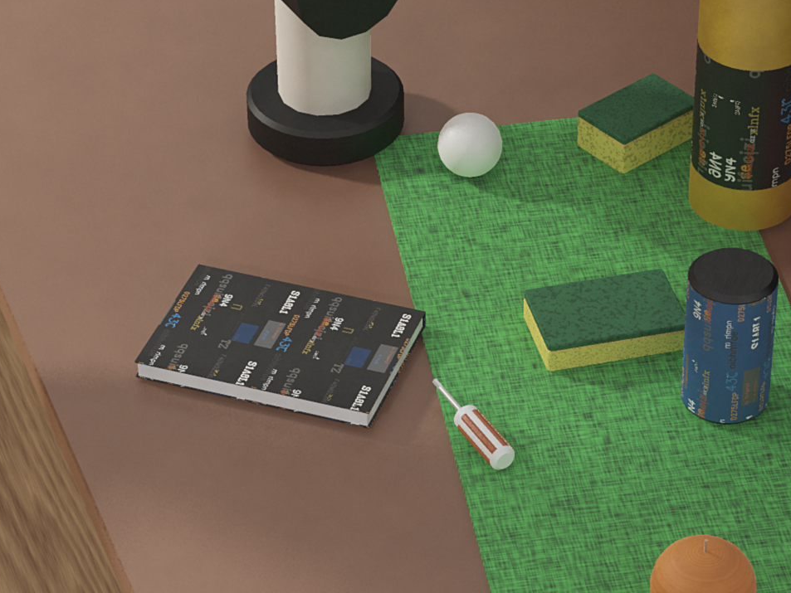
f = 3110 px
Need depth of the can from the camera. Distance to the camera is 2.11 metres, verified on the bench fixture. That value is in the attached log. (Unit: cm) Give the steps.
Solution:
Depth: about 211.0 cm (given)
Answer: 211.0 cm
